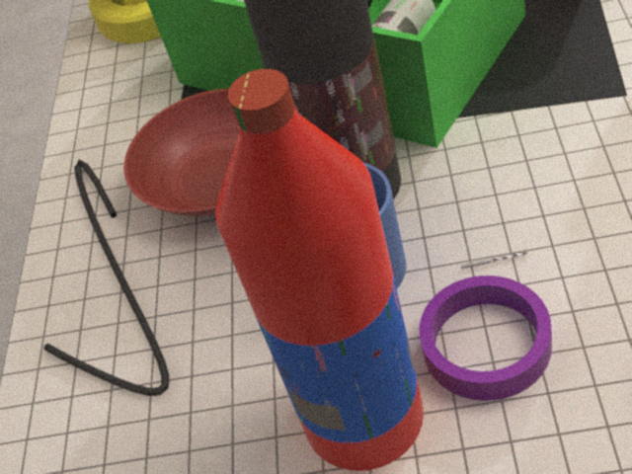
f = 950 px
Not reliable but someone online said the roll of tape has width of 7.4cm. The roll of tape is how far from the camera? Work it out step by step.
True span ≈ 9.3 cm
Endpoints: (420, 338), (551, 338)
Apparent span = 551 - 420 = 131 px
Distance from the camera = focal length * true span / apparent span = 950 * 9.3 / 131 = 67.4 cm
